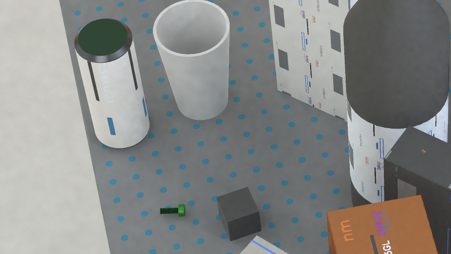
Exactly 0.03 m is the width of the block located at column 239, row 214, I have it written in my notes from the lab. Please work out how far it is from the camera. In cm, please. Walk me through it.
Physical span = 3.0 cm (from the question)
Endpoints: (220, 220), (257, 207)
Span in the image = sqrt((257 - 220)**2 + (220 - 207)**2) = 39 px
Focal length ~ 1710 px
Distance from the camera = focal length * physical span / span in the image = 1710 * 3.0 / 39 = 131.5 cm
